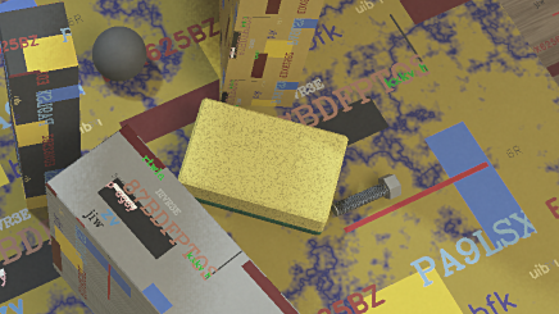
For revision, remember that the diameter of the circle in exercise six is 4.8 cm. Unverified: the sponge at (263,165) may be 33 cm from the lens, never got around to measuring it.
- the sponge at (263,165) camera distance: 85.8 cm.
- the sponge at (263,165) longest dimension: 10.6 cm.
